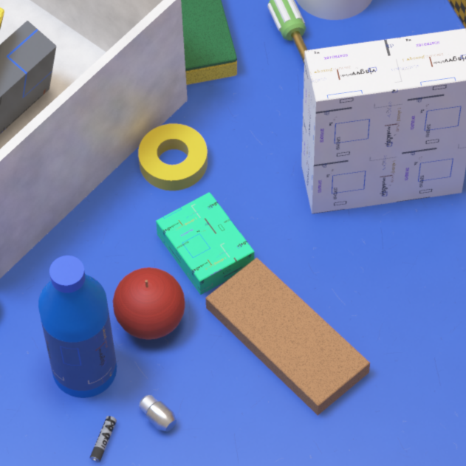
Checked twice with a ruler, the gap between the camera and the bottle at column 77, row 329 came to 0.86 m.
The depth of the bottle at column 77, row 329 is 0.86 m.
